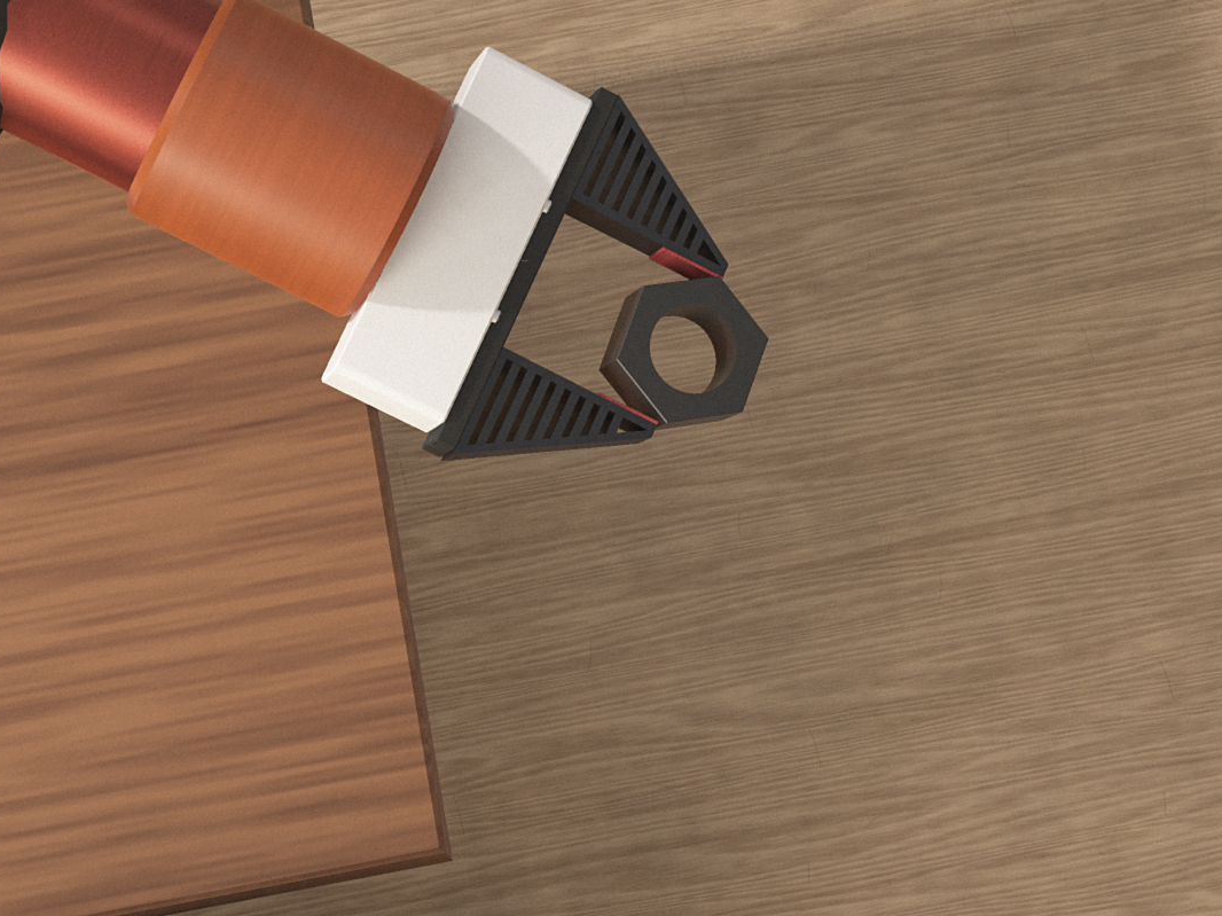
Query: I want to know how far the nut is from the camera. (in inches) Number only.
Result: 30
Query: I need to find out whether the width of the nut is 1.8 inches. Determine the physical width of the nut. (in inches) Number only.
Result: 1.7
